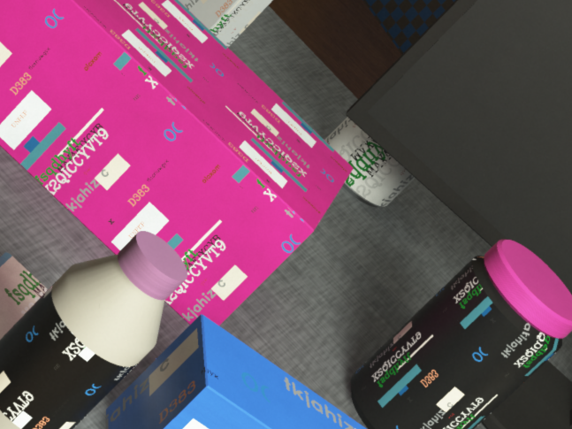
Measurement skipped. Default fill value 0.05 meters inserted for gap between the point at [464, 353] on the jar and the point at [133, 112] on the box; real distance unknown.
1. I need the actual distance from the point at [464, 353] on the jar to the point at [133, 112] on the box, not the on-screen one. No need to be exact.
about 0.24 meters
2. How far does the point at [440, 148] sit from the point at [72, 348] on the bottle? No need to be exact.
about 0.53 meters
